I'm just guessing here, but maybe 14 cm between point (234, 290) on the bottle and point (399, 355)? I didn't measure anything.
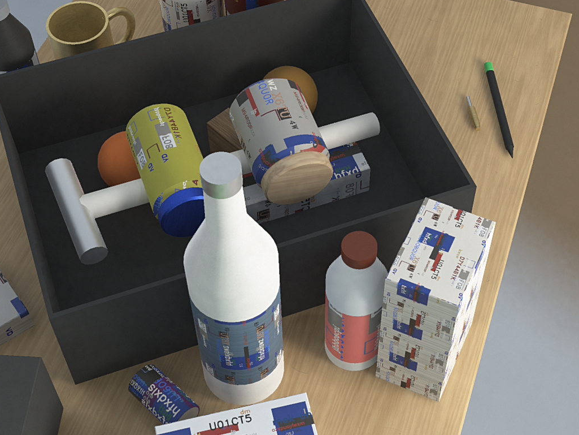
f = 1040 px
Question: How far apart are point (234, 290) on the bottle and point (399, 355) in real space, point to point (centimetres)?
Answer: 19.4

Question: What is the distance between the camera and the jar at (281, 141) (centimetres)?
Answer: 98.9

